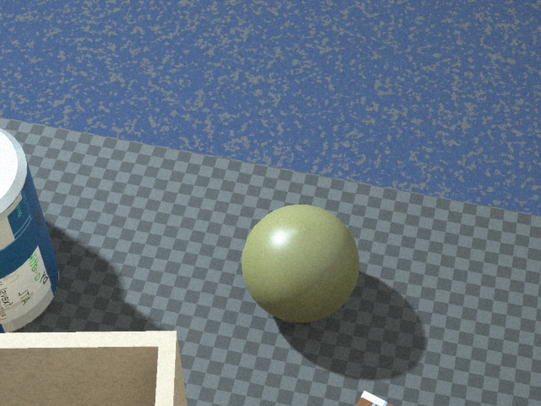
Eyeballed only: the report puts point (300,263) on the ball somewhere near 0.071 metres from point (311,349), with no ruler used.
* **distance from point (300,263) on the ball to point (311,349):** 0.064 metres.
